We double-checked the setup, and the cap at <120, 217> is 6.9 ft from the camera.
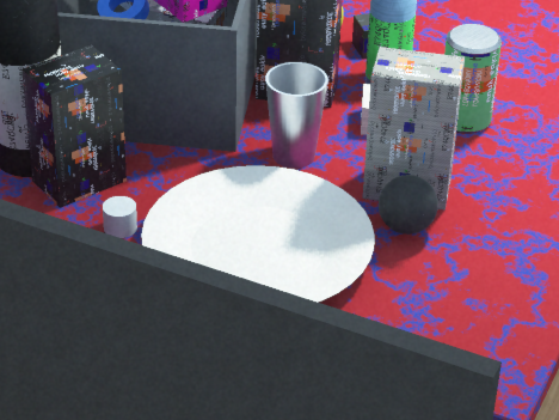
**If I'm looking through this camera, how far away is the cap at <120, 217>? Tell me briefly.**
6.9 ft.

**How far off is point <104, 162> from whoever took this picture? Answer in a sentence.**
The camera is 7.2 ft from point <104, 162>.

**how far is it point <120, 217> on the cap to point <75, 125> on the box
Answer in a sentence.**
It comes to 0.5 ft.

